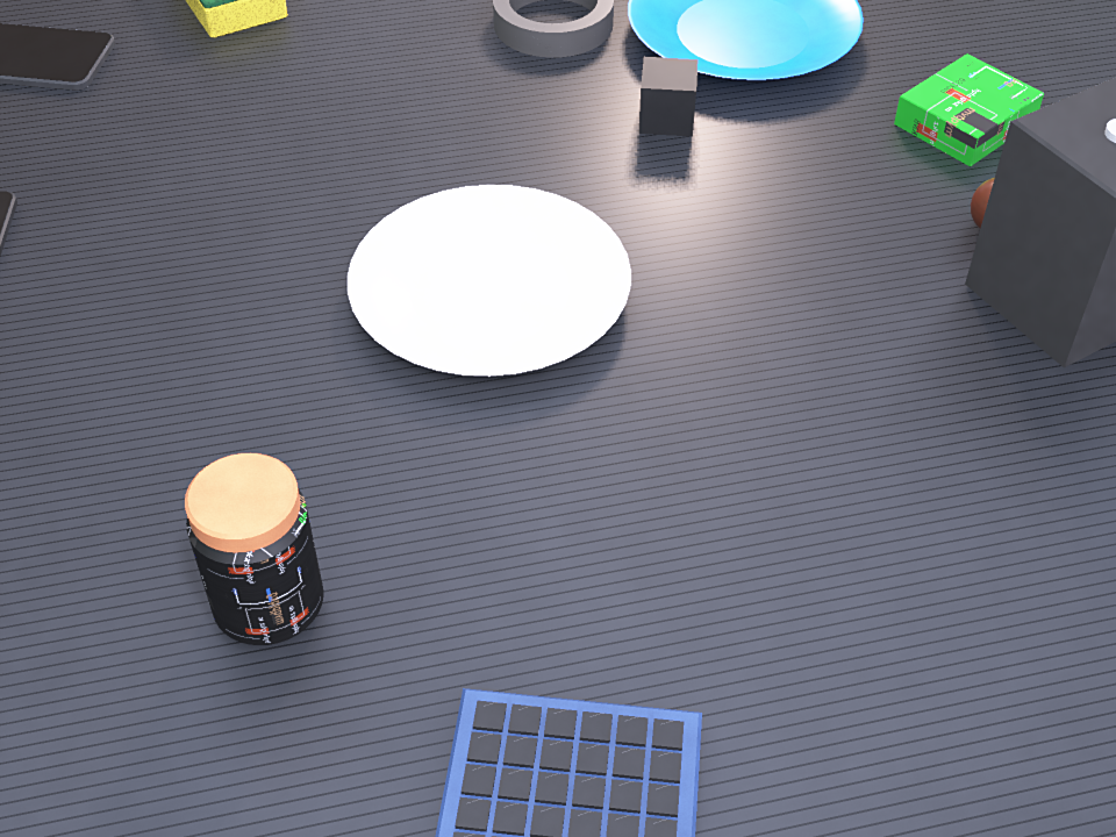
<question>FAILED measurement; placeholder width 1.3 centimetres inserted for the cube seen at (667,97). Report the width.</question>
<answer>4.3 centimetres</answer>
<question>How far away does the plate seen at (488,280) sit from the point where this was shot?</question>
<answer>101.8 centimetres</answer>
